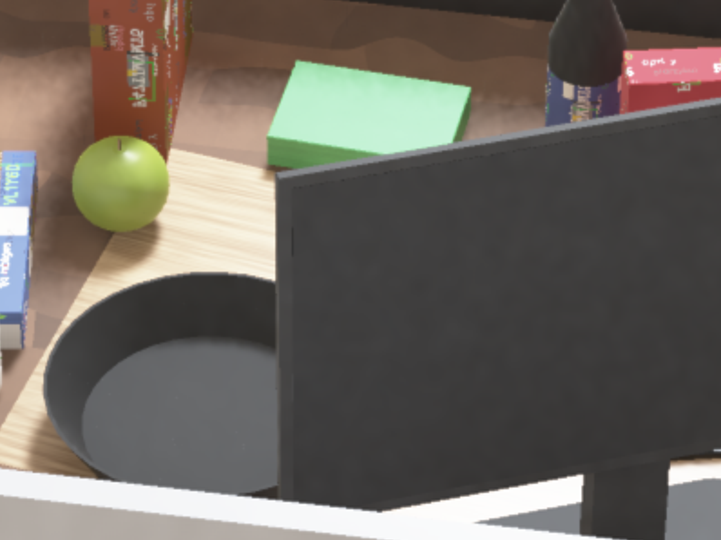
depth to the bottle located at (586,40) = 332 cm
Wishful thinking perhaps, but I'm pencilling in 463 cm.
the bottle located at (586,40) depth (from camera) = 332 cm
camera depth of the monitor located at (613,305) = 291 cm
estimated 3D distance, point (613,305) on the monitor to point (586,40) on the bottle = 45 cm
